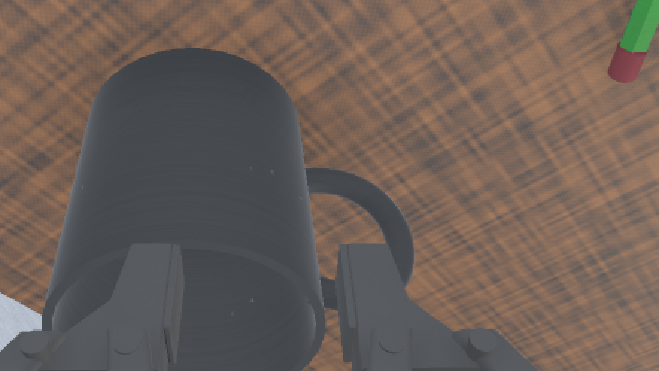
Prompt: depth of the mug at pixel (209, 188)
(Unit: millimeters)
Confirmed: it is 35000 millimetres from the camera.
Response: About 191 millimetres, going by the photo. Is 35000 millimetres a typo?

